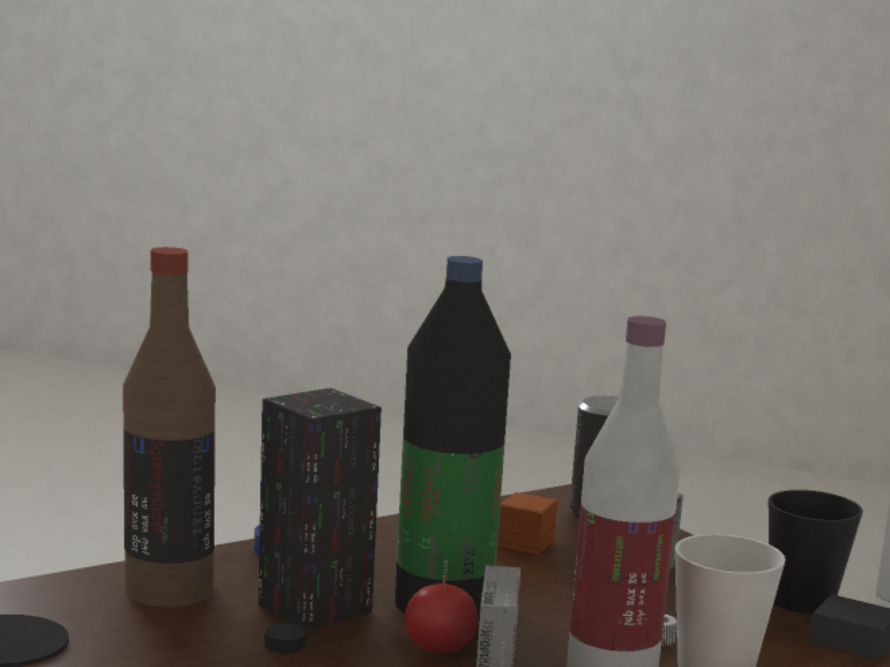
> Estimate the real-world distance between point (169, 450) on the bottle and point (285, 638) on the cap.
About 0.19 metres.
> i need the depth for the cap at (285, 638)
About 1.38 metres.
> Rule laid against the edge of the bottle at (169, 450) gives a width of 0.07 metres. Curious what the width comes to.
0.07 metres.
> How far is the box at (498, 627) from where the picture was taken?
About 1.26 metres.
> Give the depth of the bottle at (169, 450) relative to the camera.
About 1.32 metres.
